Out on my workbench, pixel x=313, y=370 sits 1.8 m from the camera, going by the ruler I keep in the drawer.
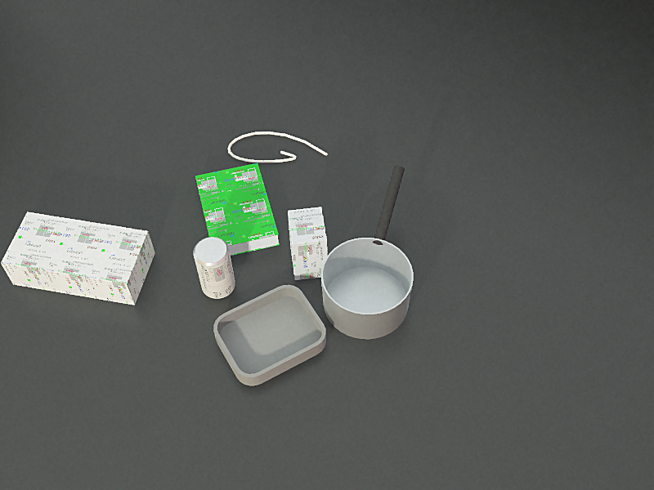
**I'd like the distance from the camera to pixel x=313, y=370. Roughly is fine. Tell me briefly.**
1.8 m from the camera.

